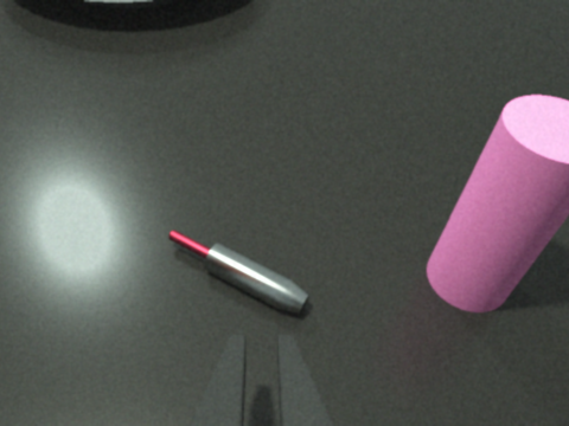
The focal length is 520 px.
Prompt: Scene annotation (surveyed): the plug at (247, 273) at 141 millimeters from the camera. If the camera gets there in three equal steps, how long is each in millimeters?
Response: 47 millimeters

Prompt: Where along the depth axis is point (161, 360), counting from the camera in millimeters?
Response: 131 millimeters

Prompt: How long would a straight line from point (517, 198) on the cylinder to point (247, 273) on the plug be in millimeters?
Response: 68 millimeters

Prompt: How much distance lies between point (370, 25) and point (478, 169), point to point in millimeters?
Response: 149 millimeters

